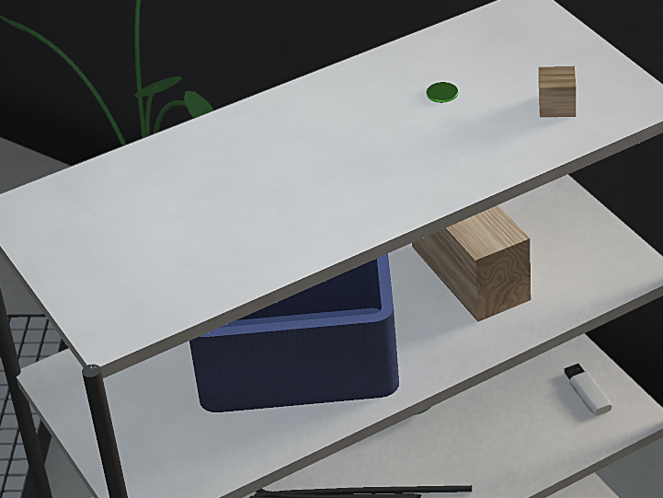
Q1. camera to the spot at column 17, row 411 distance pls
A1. 1.257 m

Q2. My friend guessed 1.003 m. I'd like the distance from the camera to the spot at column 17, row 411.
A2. 1.257 m

